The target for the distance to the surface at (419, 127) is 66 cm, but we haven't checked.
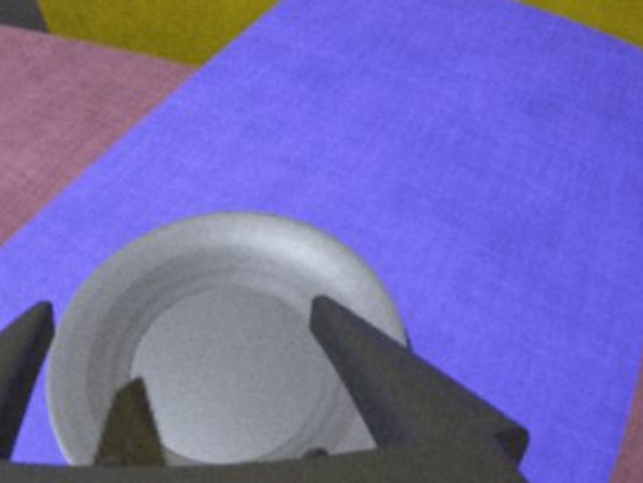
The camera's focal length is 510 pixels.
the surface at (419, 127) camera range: 30.2 cm
